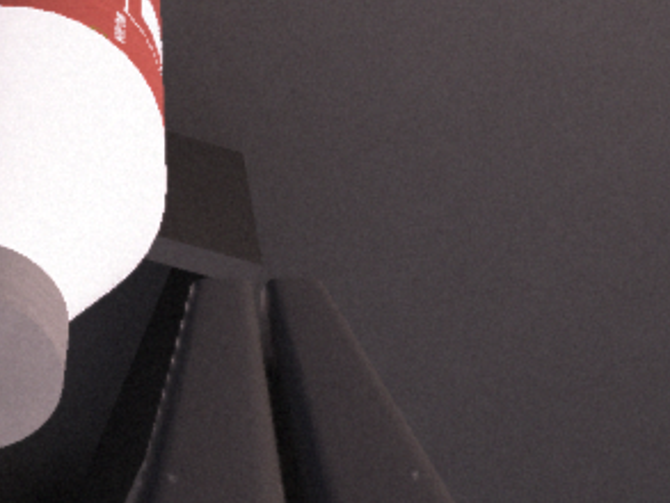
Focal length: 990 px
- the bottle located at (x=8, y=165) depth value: 15.4 centimetres
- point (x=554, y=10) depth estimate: 31.6 centimetres
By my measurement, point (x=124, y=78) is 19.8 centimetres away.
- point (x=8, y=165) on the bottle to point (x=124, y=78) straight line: 3.9 centimetres
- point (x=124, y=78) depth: 19.8 centimetres
